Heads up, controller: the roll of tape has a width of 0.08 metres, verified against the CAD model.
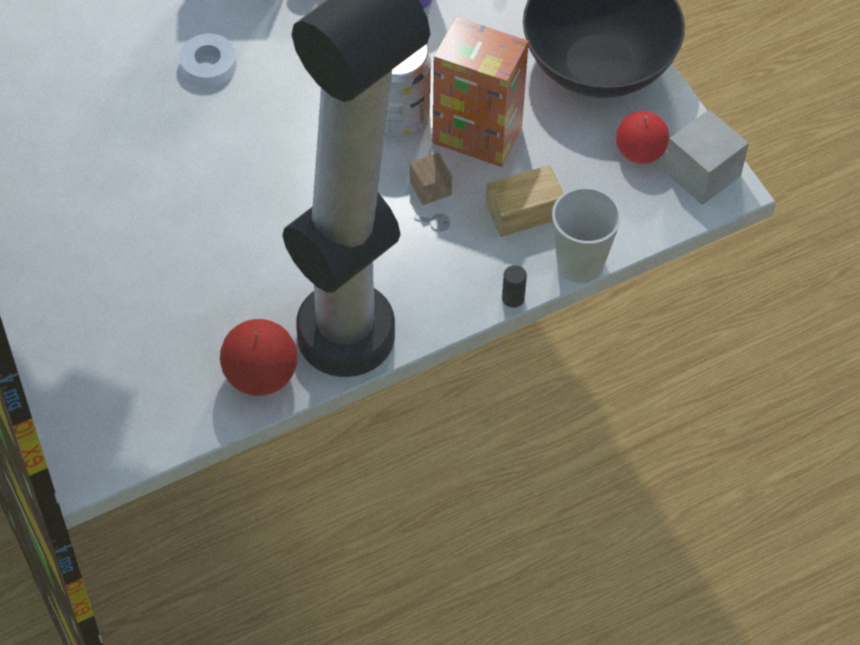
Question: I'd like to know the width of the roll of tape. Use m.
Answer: 0.08 metres

